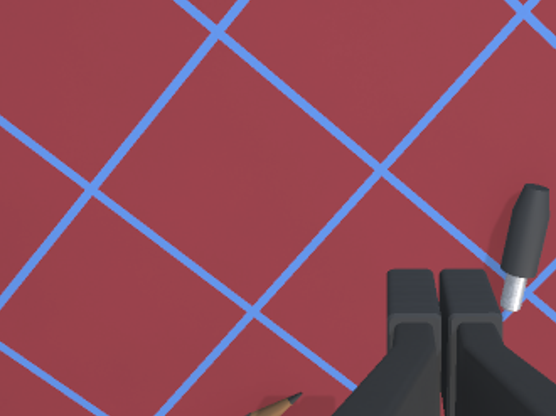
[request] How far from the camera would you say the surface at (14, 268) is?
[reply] 19.2cm
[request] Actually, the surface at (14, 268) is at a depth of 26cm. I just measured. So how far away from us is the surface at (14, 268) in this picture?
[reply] 26cm
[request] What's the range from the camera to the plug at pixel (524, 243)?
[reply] 21.8cm
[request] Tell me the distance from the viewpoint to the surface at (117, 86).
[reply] 23.4cm
